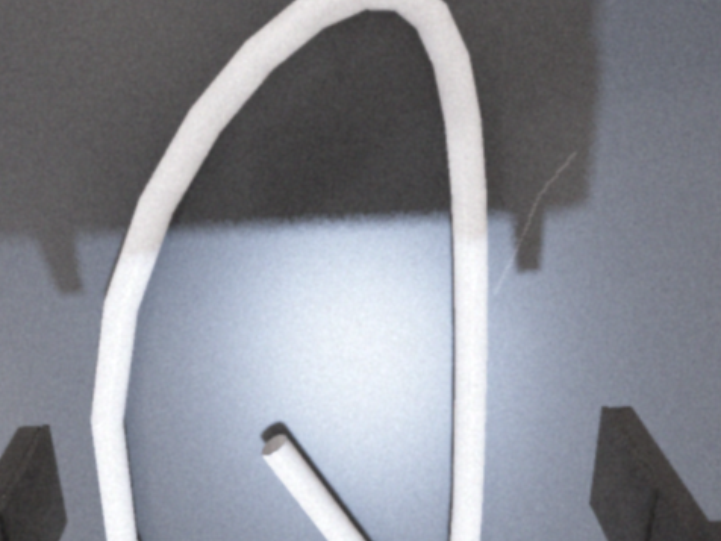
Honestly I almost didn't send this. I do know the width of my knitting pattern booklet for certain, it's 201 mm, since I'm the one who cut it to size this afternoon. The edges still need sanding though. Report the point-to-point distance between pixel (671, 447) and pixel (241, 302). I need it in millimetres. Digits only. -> 110
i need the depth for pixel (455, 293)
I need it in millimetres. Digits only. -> 176
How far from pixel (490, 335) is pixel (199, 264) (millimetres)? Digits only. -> 67
